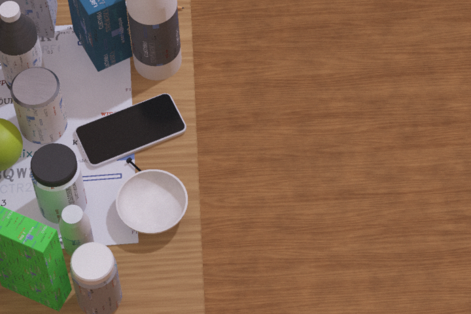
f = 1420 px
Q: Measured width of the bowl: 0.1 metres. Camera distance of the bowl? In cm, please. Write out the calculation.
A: True size = 10.0 cm (from the question)
Edges: (116, 201), (187, 201)
Size in the image = 187 - 116 = 71 px
Depth = focal length * true size / size in the image = 1420 * 10.0 / 71 = 200.0 cm
